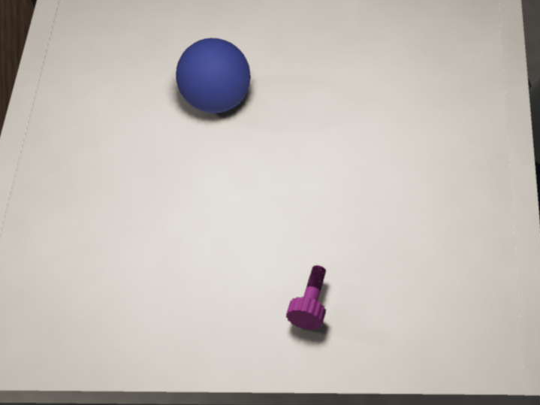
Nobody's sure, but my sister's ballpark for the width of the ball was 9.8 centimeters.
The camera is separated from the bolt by 54.8 centimeters.
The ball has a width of 4.2 centimeters.
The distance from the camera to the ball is 61.2 centimeters.
